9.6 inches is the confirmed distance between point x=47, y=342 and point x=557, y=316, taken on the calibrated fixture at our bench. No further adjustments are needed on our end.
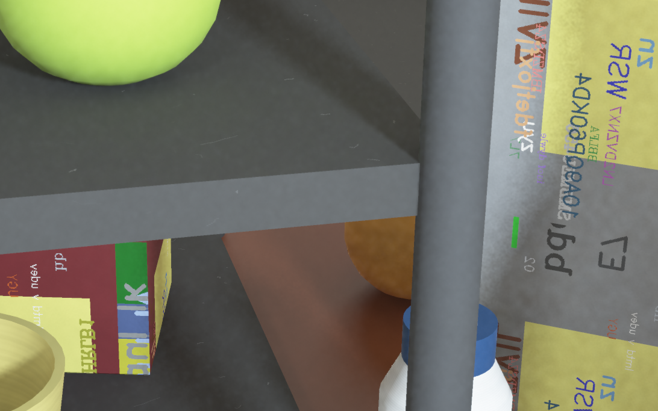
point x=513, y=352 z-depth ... 30.6 inches.
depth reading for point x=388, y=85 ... 24.3 inches.
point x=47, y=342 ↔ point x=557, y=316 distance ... 9.6 inches.
